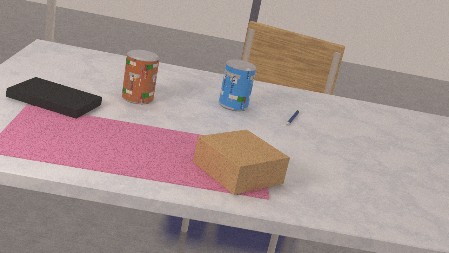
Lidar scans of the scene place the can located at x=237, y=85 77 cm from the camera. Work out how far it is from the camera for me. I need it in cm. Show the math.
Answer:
Depth ≈ 77.0 cm, as given
Answer: 77.0 cm
